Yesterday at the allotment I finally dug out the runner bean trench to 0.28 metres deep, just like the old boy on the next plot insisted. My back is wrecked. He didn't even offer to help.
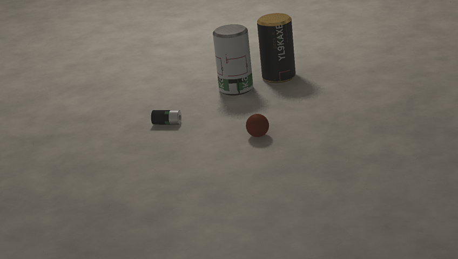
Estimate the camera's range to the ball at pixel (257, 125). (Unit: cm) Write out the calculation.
Physical size ≈ 3.8 cm
Edges: (246, 125), (268, 125)
Size in pixels = 268 - 246 = 22 px
Focal length ≈ 960 px
Depth = focal length * physical size / size in pixels = 960 * 3.8 / 22 = 165.8 cm
